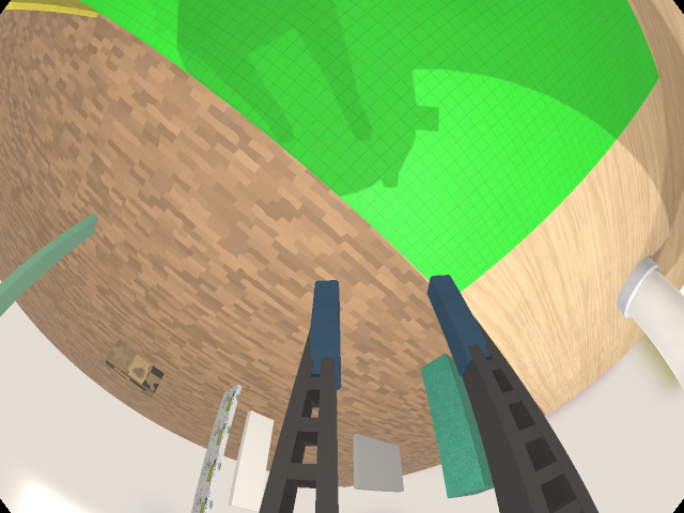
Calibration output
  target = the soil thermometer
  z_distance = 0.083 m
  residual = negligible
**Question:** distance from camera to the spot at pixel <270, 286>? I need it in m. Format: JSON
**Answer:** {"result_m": 1.219}

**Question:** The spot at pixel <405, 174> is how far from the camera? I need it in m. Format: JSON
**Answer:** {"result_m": 0.146}

